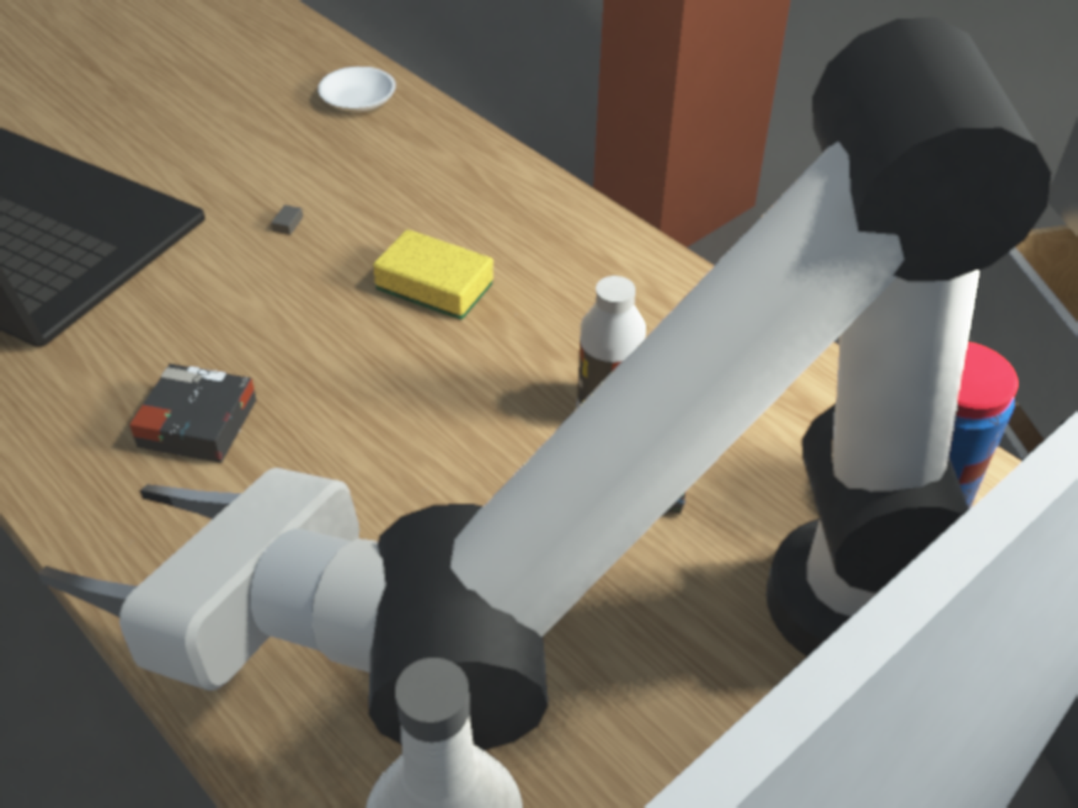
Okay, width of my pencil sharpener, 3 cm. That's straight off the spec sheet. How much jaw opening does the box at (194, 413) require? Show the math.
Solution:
Depth ~ 99.4 cm
Opposite edges: (144, 403), (243, 422)
Apparent size = sqrt((243 - 144)**2 + (422 - 403)**2) = 101 px
Focal length ~ 1210 px
True size = depth * apparent size / focal length = 99.4 * 101 / 1210 = 8.3 cm
